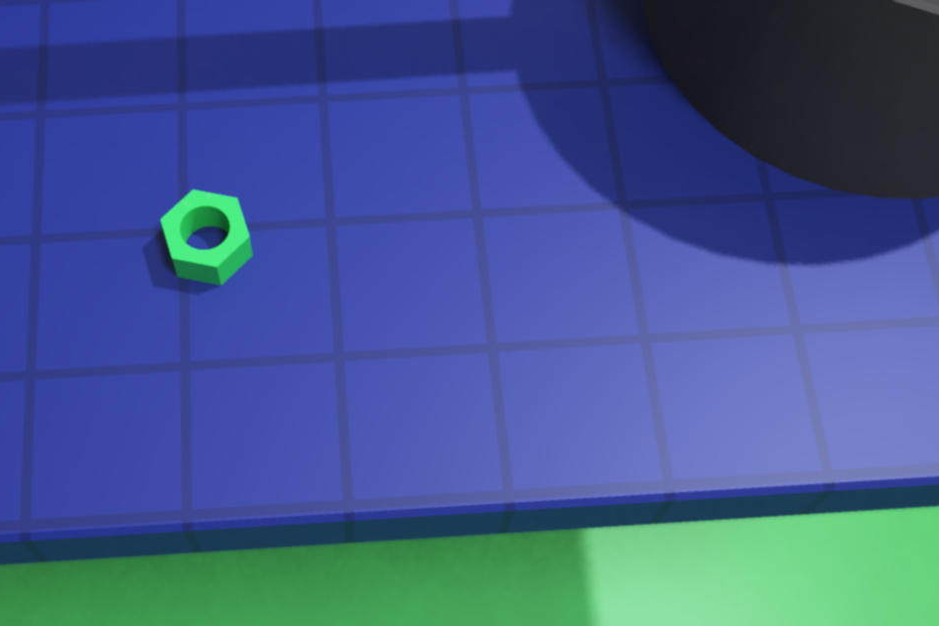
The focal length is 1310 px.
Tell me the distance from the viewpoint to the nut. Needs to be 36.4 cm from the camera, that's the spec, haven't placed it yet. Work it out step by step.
Real size ~ 2.5 cm
Edge pixels: (170, 248), (245, 226)
Apparent size = sqrt((245 - 170)**2 + (248 - 226)**2) = 78 px
Distance from the camera = focal length * real size / apparent size = 1310 * 2.5 / 78 = 42.0 cm
